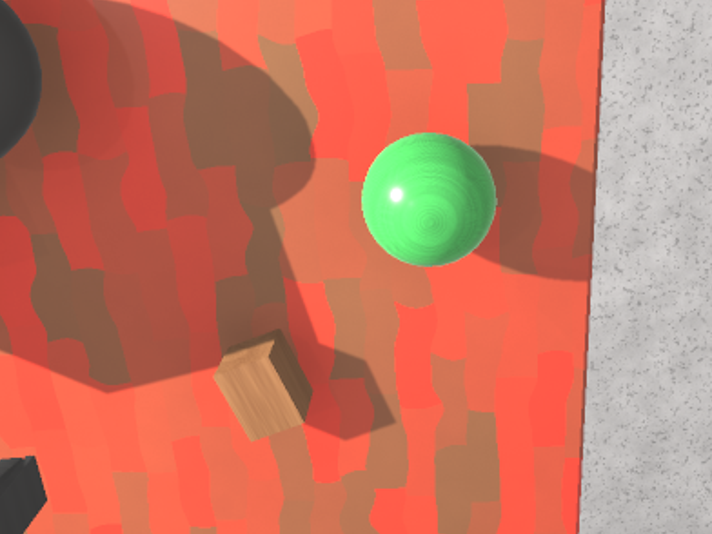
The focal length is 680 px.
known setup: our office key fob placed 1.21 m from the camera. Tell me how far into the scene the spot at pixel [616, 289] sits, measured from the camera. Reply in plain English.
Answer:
The z-distance from the camera to the spot at pixel [616, 289] is 1.16 m.
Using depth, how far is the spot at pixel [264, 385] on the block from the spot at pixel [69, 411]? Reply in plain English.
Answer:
From the spot at pixel [264, 385] on the block to the spot at pixel [69, 411] it is 0.09 m.
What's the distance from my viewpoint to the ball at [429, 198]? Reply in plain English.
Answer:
The distance from the camera to the ball at [429, 198] is 0.21 m.
